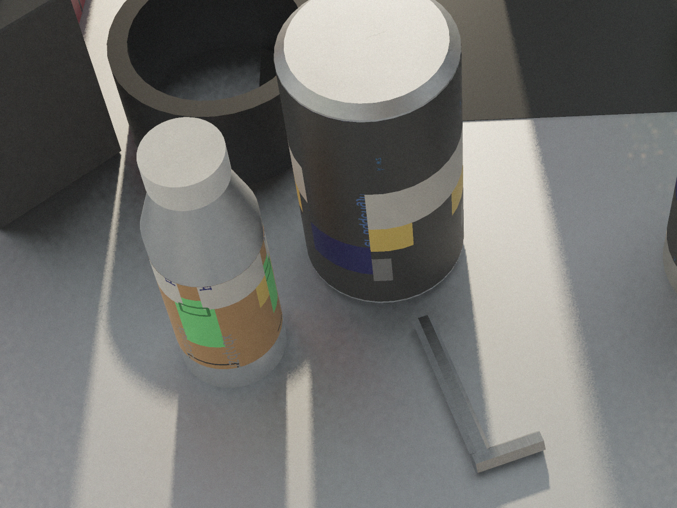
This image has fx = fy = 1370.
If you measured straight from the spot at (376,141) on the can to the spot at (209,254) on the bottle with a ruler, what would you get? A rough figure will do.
About 7 cm
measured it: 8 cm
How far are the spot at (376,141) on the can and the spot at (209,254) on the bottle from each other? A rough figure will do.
8 cm
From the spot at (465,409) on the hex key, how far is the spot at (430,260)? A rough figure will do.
About 7 cm
